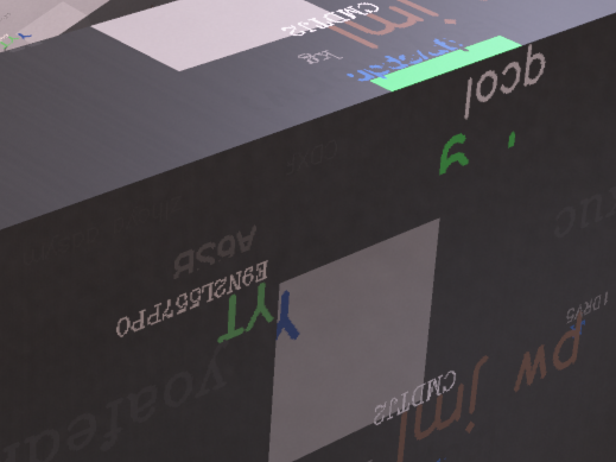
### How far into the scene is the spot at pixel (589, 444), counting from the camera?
About 55.1 cm.

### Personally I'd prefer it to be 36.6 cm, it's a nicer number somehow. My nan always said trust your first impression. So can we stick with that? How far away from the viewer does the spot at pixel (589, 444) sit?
About 55.1 cm.

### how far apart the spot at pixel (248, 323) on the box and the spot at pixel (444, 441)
About 8.1 cm.

